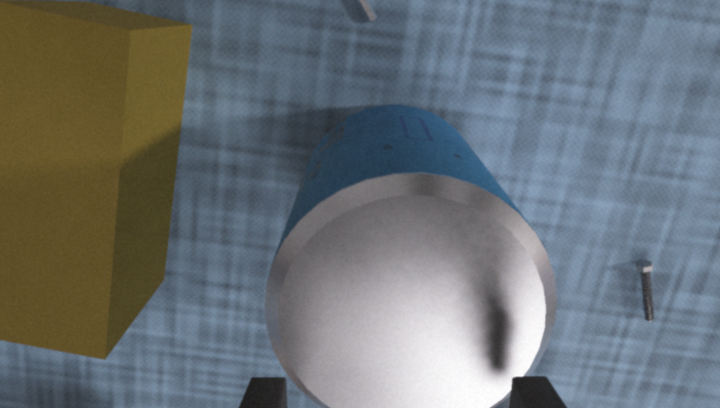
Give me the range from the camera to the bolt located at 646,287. Around 255 mm
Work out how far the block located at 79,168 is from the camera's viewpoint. Around 179 mm
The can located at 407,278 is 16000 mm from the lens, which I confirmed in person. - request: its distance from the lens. I think there's been a mix-up: it looks like 139 mm, not 16000 mm.
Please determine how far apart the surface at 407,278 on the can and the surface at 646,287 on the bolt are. Around 165 mm
